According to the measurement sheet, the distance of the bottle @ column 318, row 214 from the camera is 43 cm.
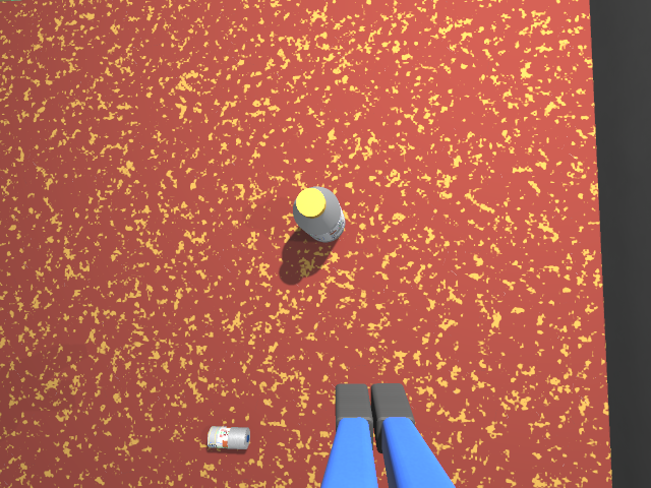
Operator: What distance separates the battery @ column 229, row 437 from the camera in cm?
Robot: roughly 54 cm
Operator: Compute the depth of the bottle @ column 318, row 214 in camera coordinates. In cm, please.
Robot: 43 cm
